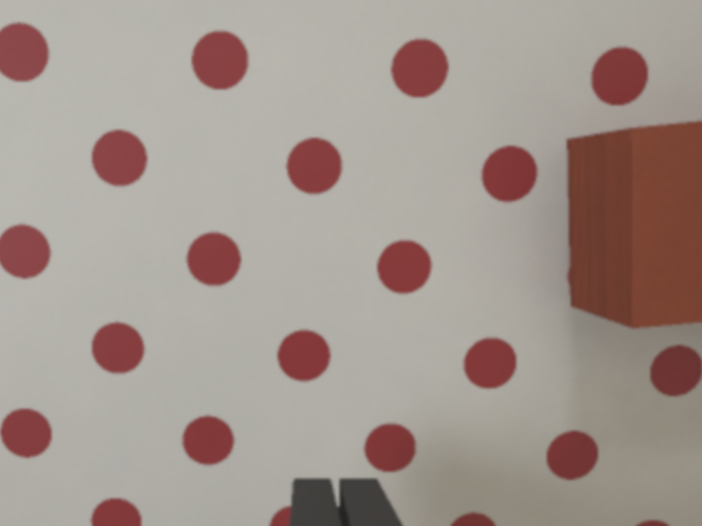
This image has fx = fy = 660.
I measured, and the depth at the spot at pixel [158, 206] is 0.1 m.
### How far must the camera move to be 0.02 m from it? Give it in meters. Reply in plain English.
That would be 0.08 m.

